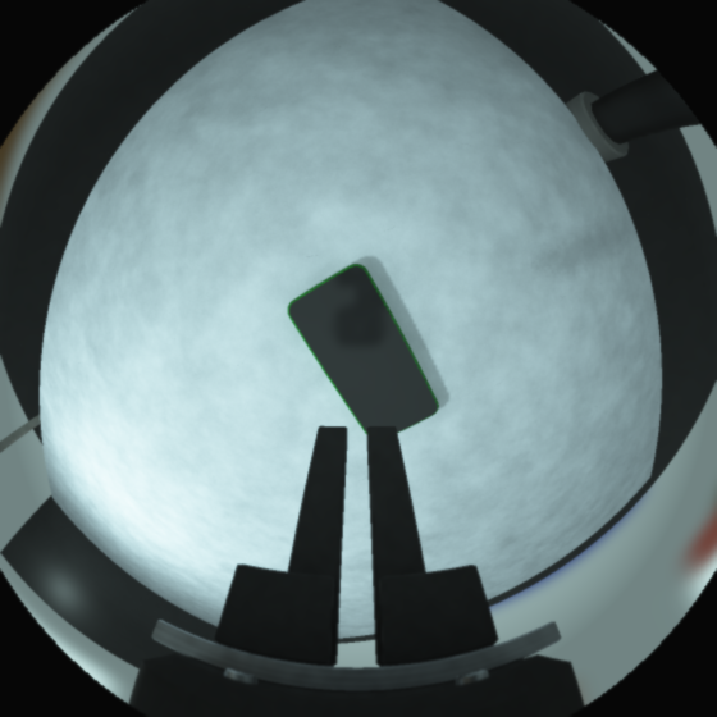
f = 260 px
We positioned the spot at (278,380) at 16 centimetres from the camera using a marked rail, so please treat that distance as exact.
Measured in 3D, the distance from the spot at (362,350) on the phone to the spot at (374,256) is 5 centimetres.
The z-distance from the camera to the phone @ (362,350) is 15 centimetres.
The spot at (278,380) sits 16 centimetres from the camera.
